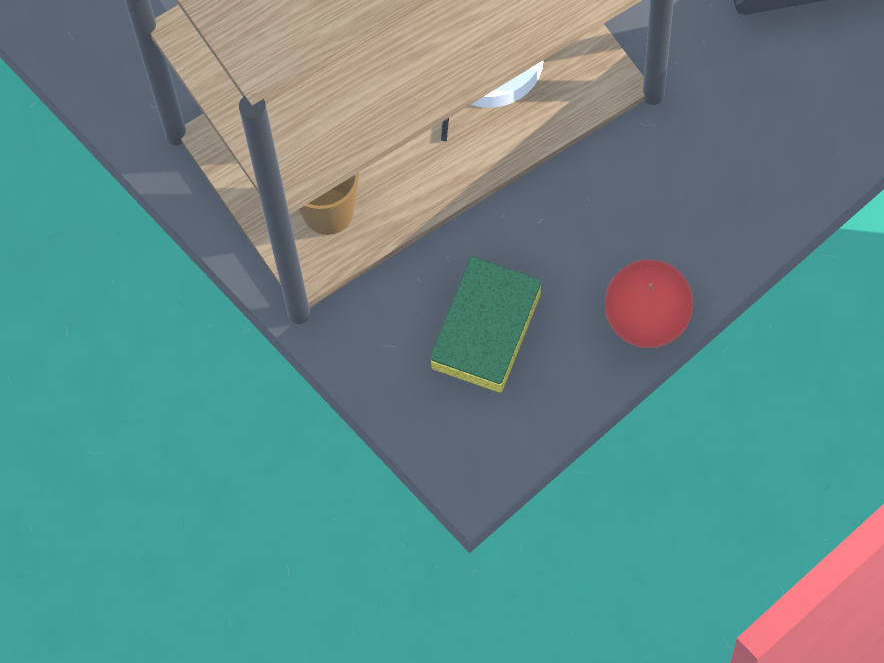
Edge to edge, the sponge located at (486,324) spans 0.07 m.
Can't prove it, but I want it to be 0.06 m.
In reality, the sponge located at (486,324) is 0.07 m wide.
